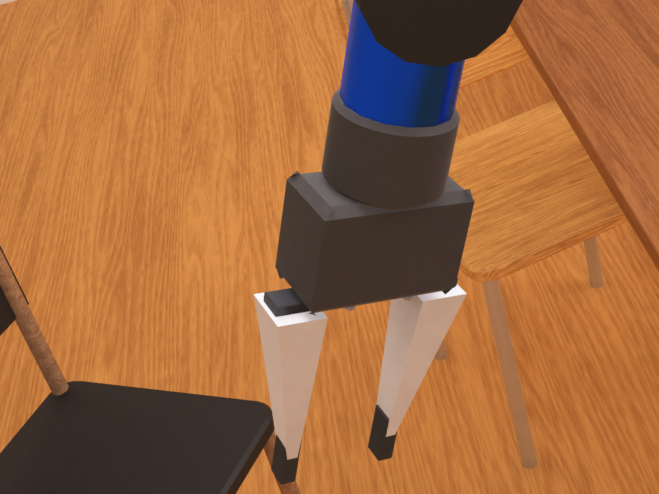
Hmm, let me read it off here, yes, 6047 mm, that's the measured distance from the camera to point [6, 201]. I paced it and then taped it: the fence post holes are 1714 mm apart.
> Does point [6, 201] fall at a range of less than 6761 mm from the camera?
Yes.
